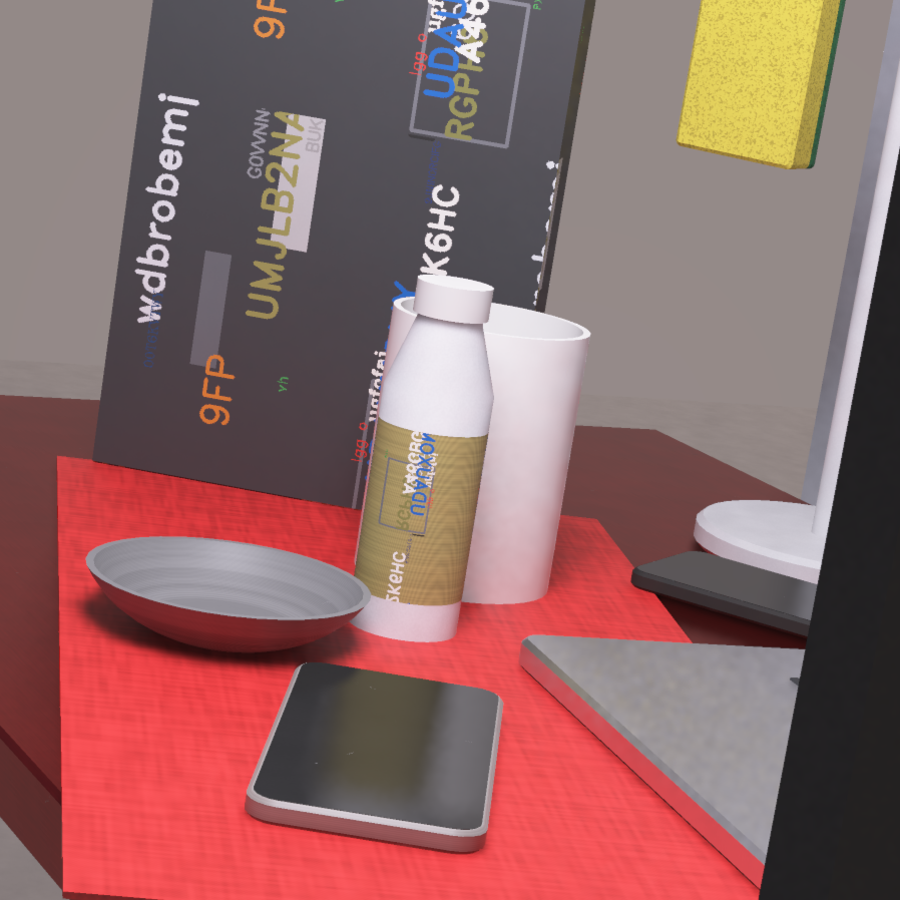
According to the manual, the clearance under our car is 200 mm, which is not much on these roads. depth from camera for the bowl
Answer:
1077 mm
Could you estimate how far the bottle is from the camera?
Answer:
1058 mm
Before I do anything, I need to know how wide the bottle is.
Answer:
44 mm
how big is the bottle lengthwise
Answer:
144 mm
